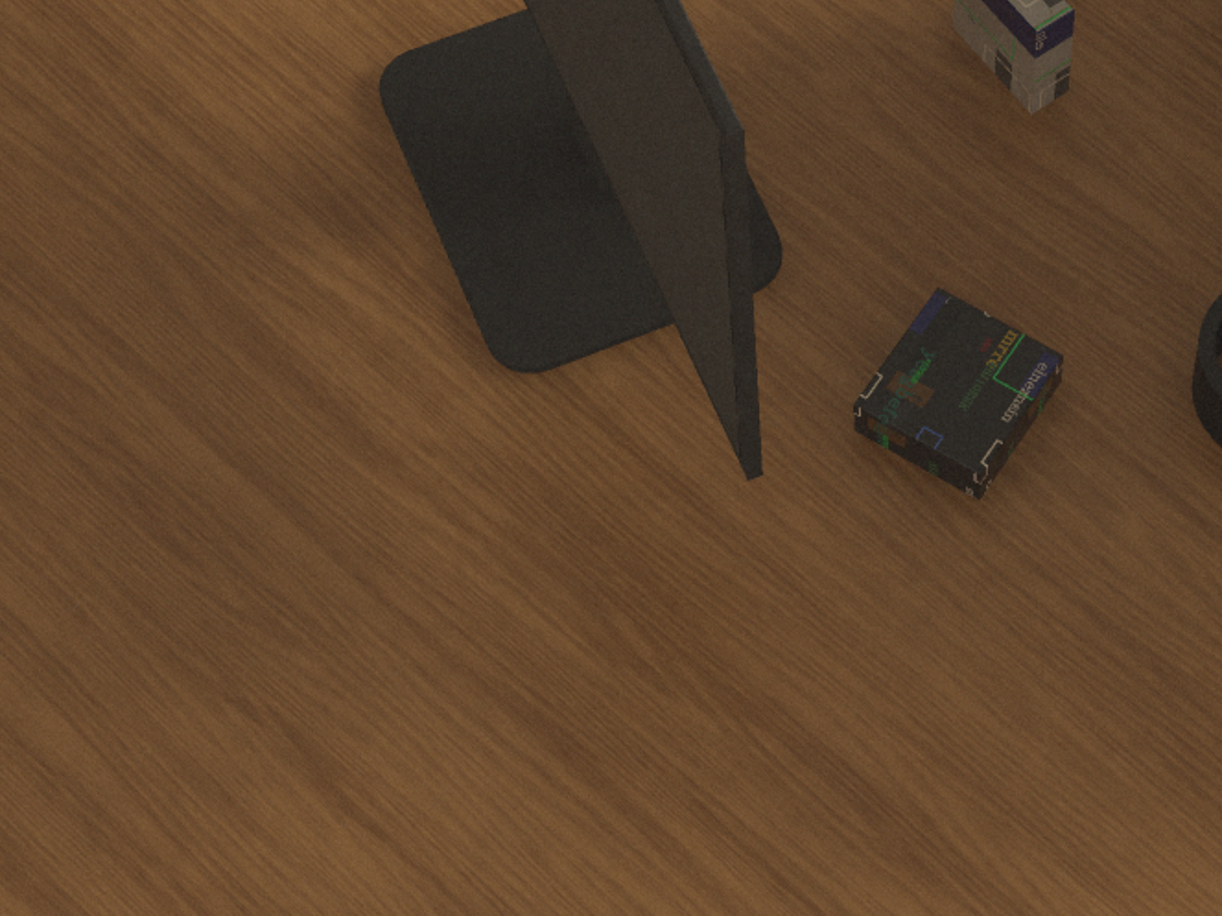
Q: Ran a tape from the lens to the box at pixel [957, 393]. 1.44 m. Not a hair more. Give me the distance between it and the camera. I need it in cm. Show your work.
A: Depth ≈ 144.0 cm (as stated)
Answer: 144.0 cm
